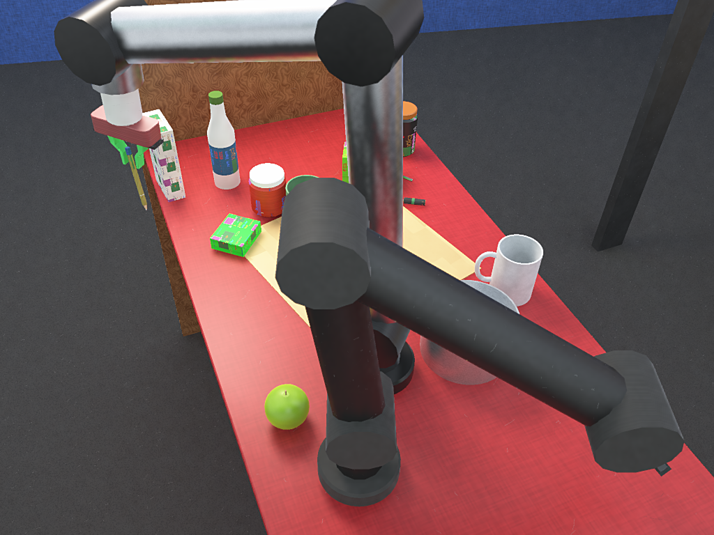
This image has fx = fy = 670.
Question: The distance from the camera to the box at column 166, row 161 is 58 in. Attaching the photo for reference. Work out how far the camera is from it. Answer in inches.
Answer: 58

